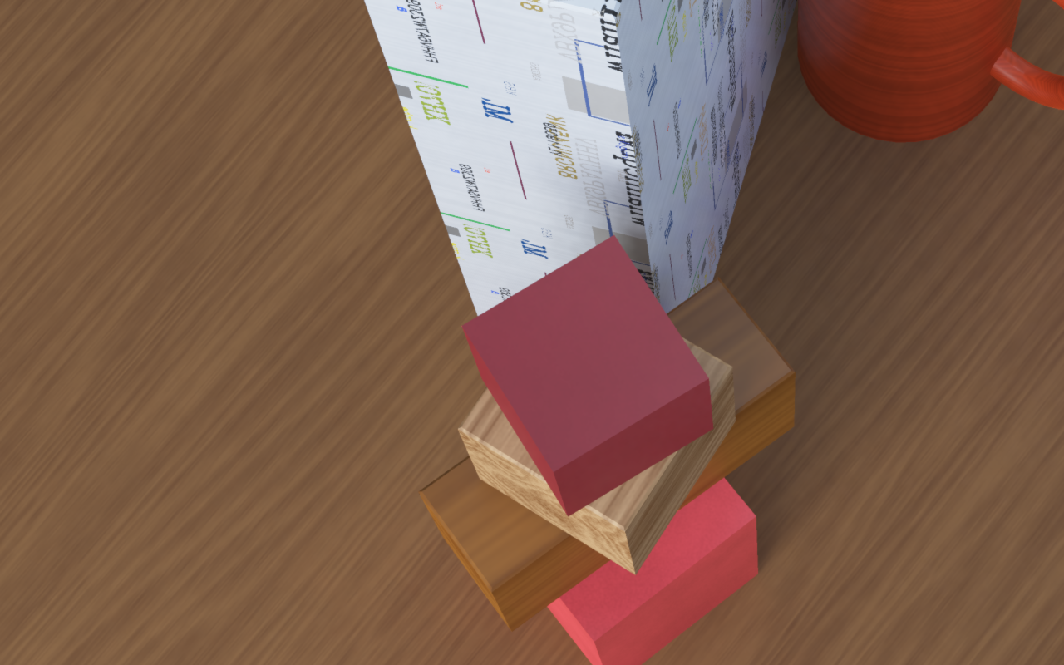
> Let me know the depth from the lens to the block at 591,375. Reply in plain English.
The camera is 533 millimeters from the block at 591,375.
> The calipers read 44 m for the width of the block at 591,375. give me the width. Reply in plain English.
That 44 m doesn't fit this picture. I'd estimate 44 millimeters.
